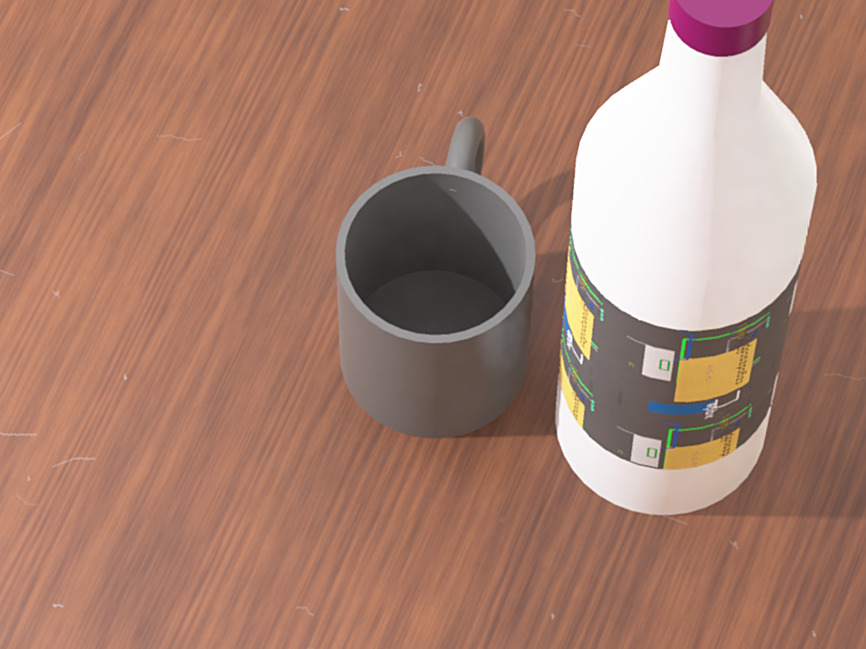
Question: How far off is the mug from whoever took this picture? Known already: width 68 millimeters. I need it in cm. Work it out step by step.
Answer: Physical size = 6.8 cm (as stated)
Endpoints: (337, 281), (533, 274)
Size in pixels = √((533 − 337)² + (281 − 274)²) = 196 px
Focal length ≈ 3680 px
Depth = focal length × physical size / size in pixels = 3680 × 6.8 / 196 = 127.7 cm
